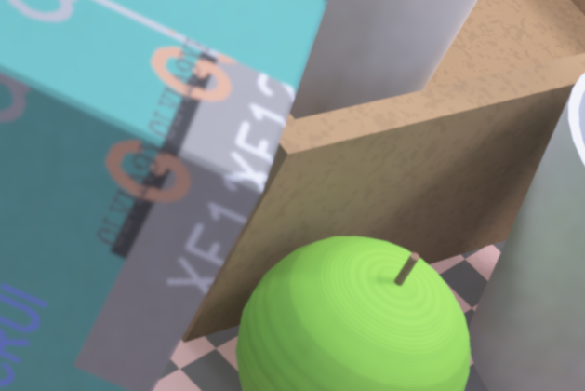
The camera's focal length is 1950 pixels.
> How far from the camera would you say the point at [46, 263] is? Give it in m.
About 0.335 m from the camera.
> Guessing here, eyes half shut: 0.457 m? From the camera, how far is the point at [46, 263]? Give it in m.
0.335 m.
